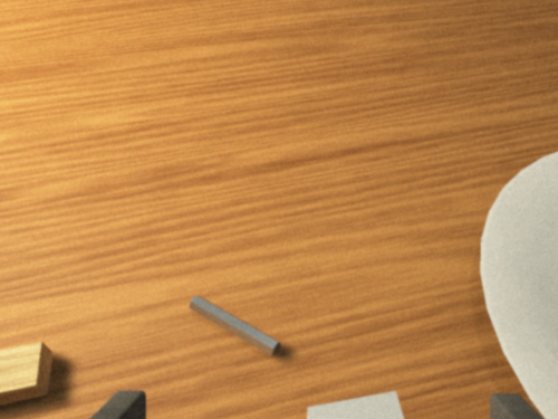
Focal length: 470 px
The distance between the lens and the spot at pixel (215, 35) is 46.1 centimeters.
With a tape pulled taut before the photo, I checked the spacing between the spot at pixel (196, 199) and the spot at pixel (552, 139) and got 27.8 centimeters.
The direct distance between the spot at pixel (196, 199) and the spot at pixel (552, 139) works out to 27.8 centimeters.
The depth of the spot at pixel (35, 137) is 37.8 centimeters.
